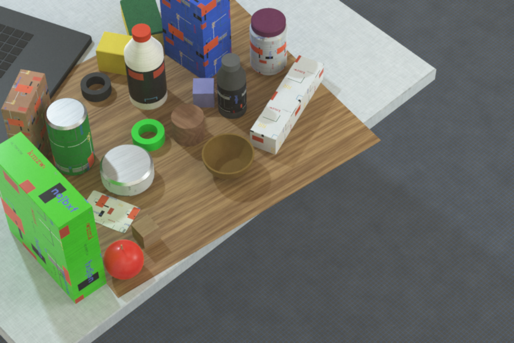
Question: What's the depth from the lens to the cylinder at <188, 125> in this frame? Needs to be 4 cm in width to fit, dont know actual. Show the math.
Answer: Real size ≈ 5.2 cm
Opposite edges: (172, 126), (204, 124)
Apparent size = √((204 - 172)² + (126 - 124)²) = 32 px
Focal length ≈ 1260 px
Distance from the camera = focal length × real size / apparent size = 1260 × 5.2 / 32 = 204.8 cm
